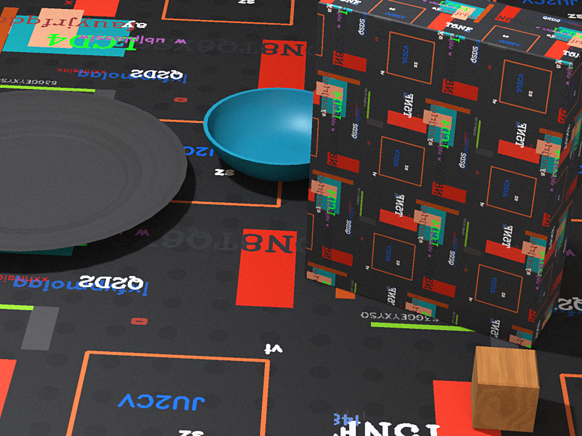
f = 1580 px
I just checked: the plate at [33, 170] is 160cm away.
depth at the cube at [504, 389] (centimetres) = 127.1
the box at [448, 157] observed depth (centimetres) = 133.1
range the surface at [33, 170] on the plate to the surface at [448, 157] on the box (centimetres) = 47.8
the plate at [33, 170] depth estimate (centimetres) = 160
